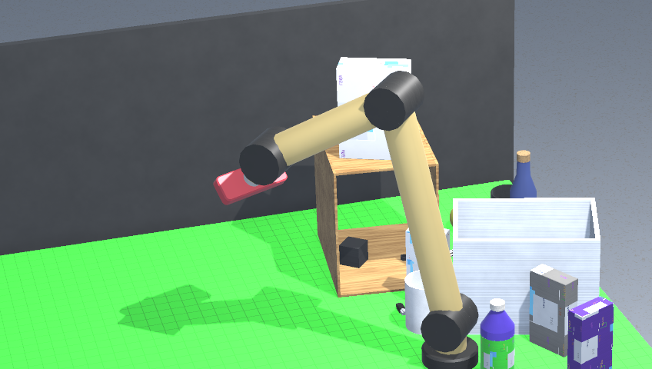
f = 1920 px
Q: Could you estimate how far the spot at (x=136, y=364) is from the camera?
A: Depth: 3.96 metres.
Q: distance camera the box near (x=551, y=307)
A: Its depth is about 3.9 metres.
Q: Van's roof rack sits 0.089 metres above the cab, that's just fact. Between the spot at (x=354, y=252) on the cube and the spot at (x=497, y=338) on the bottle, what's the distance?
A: Roughly 0.59 metres in a straight line.
